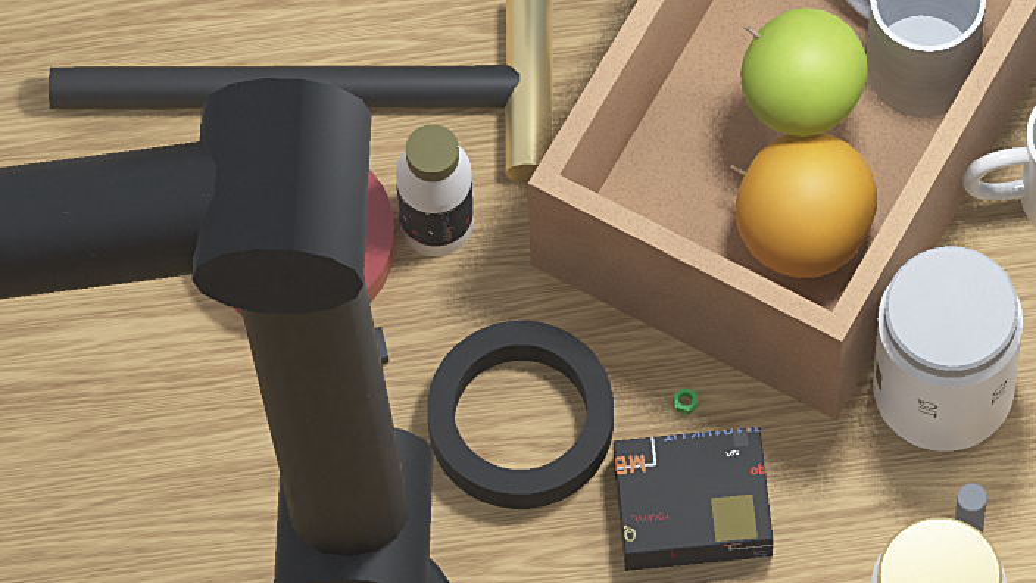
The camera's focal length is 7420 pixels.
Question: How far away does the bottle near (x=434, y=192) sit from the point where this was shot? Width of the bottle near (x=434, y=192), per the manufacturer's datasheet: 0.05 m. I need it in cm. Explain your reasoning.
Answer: Real size = 5.0 cm (from the question)
Edges: (398, 191), (471, 188)
Apparent size = sqrt((471 - 398)^2 + (191 - 188)^2) = 73 px
Distance from the camera = focal length * real size / apparent size = 7420 * 5.0 / 73 = 508.2 cm
